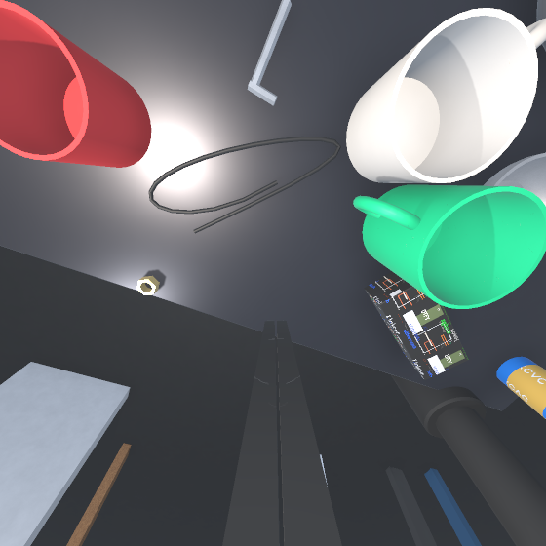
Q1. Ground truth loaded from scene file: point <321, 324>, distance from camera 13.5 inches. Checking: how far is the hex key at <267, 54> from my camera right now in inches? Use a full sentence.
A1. Measured from the camera, the hex key at <267, 54> is 8.5 inches away.

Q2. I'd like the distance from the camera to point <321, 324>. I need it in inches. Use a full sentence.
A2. Along the camera's viewing axis, point <321, 324> is 13.5 inches out.

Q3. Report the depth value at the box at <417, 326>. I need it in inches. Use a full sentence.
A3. The camera is separated from the box at <417, 326> by 11.4 inches.

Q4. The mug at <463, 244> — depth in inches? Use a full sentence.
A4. Seen from the camera, the mug at <463, 244> lies at a depth of 9.9 inches.

